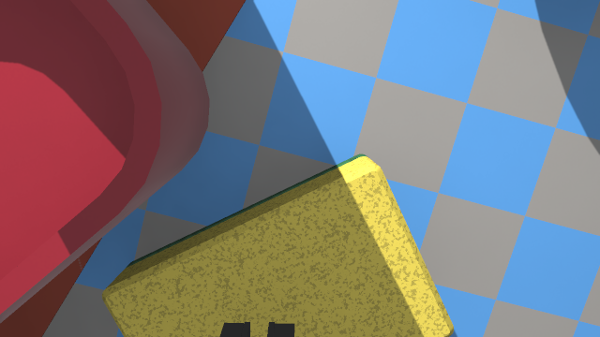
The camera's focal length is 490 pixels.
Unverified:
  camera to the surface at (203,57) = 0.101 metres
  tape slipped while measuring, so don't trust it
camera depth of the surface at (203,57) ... 0.175 metres.
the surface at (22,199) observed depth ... 0.178 metres.
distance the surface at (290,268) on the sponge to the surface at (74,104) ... 0.096 metres.
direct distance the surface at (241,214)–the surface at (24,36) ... 0.097 metres.
